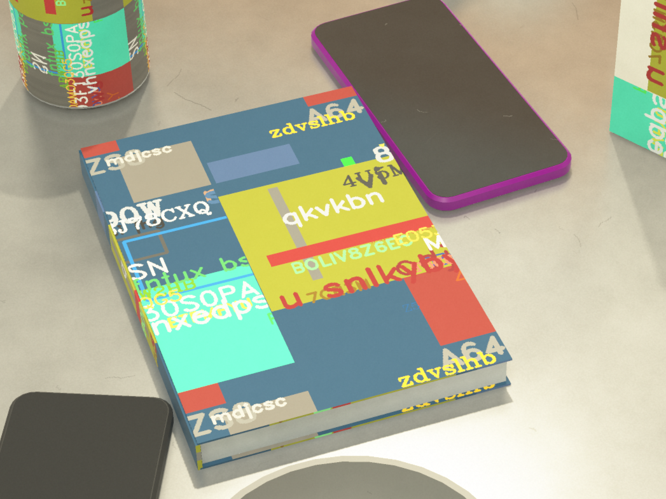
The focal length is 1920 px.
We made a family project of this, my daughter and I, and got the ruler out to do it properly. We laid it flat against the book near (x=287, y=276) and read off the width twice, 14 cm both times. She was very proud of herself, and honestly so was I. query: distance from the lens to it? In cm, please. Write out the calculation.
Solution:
Actual size ≈ 14.0 cm, as given
Opposite edges: (136, 310), (435, 228)
Size in the image = √((435 − 136)² + (310 − 228)²) = 310 px
Distance from the camera = focal length × actual size ÷ size in the image = 1920 × 14.0 ÷ 310 = 86.7 cm
